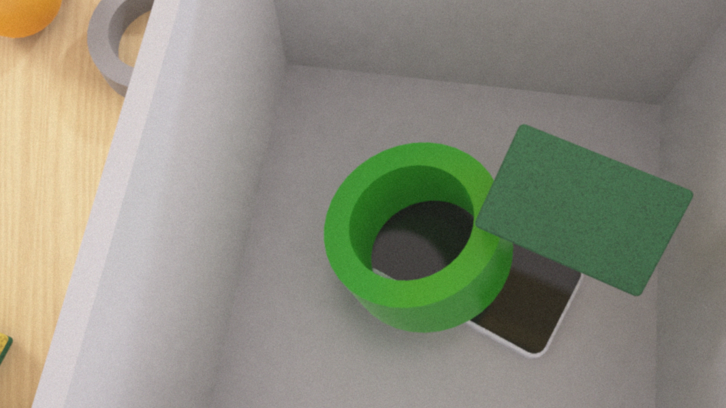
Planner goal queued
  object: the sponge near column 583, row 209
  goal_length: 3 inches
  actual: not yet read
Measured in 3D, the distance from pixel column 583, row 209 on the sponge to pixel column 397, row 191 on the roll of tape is 5 inches.
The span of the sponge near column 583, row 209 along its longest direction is 4 inches.
